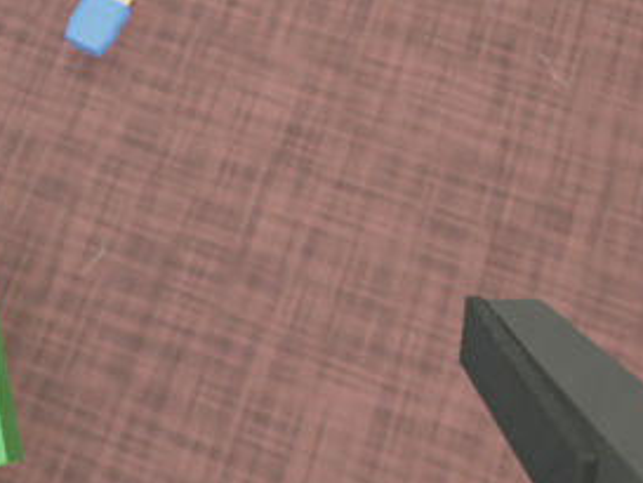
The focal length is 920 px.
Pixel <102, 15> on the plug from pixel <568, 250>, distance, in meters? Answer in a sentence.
From pixel <102, 15> on the plug to pixel <568, 250> it is 0.178 m.
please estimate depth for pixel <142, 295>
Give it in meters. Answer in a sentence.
The depth of pixel <142, 295> is 0.304 m.
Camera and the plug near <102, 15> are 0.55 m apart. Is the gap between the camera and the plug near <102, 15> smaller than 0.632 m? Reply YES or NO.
YES
